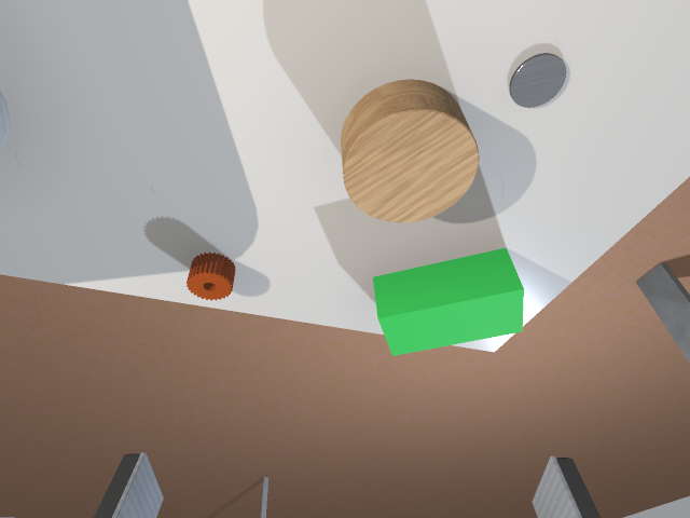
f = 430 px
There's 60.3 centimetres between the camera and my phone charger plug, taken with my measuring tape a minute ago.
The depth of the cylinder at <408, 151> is 17.4 centimetres.
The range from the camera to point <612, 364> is 206.1 centimetres.
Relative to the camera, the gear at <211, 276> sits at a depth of 24 centimetres.
